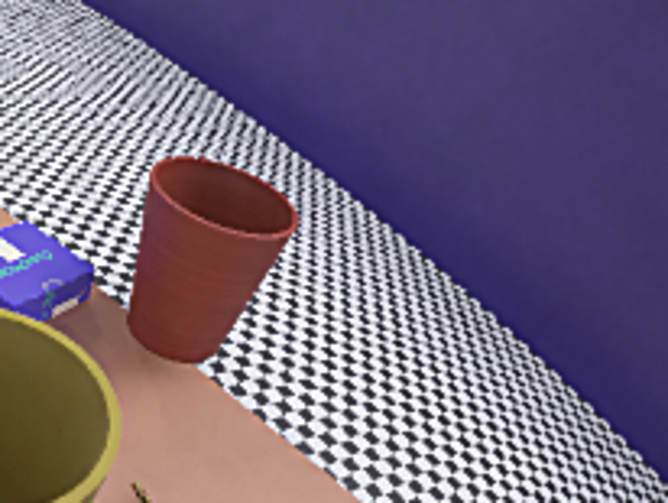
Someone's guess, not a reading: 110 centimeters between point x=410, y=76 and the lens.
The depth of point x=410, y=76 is 71.8 centimeters.
